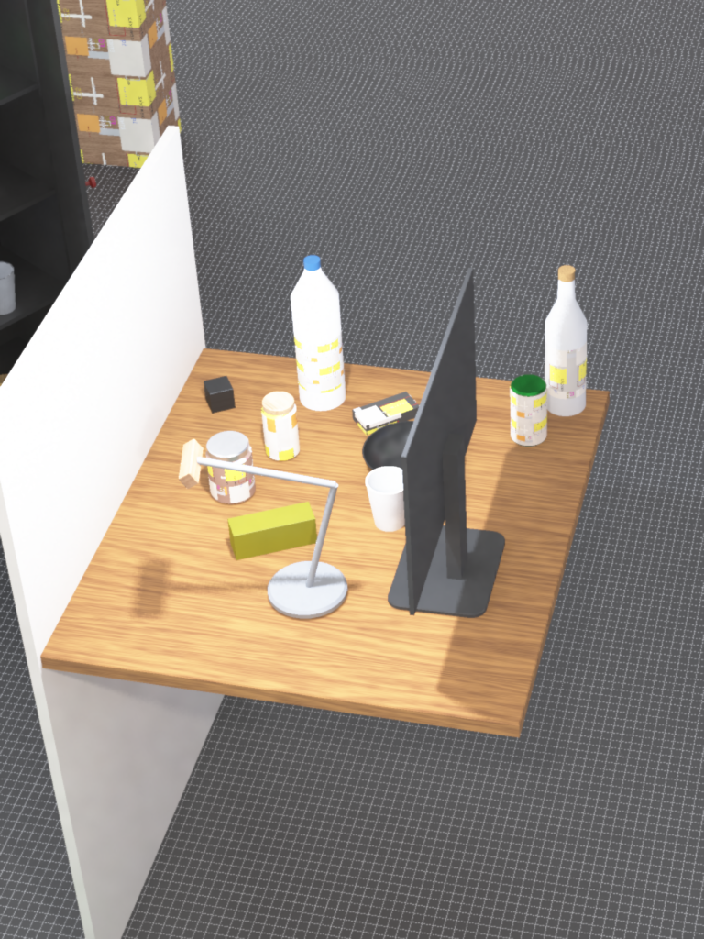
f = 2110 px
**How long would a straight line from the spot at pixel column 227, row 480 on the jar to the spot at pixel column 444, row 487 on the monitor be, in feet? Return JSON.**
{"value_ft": 1.5}

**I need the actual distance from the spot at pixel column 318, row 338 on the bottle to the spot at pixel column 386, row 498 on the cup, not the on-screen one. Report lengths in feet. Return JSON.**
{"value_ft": 1.3}

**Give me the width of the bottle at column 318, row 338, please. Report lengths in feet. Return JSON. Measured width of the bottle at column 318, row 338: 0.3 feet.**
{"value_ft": 0.3}

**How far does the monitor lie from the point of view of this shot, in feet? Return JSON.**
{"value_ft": 12.2}

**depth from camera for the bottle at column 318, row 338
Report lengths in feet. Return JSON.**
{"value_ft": 13.7}

